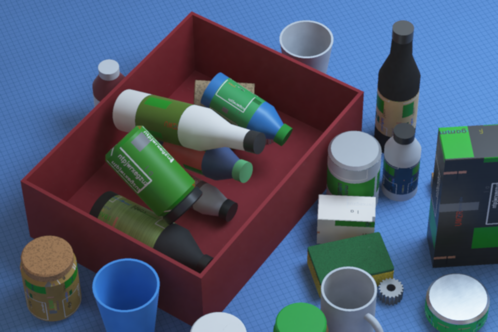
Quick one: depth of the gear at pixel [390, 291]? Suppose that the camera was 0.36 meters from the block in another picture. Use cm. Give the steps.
Physical size: about 3.3 cm
Edge pixels: (378, 291), (402, 291)
Size in pixels = 402 - 378 = 24 px
Focal length: about 1670 px
Depth = focal length * physical size / size in pixels = 1670 * 3.3 / 24 = 229.6 cm
